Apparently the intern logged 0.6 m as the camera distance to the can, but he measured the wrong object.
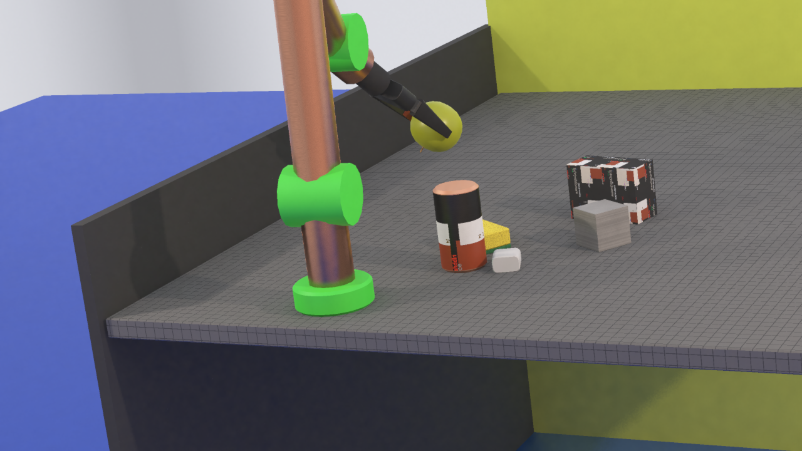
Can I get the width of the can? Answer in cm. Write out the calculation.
Depth ~ 264.1 cm
Opposite edges: (437, 229), (482, 224)
Size in pixels = sqrt((482 - 437)**2 + (229 - 224)**2) = 45 px
Focal length ~ 1850 px
Actual size = depth * size in pixels / focal length = 264.1 * 45 / 1850 = 6.4 cm
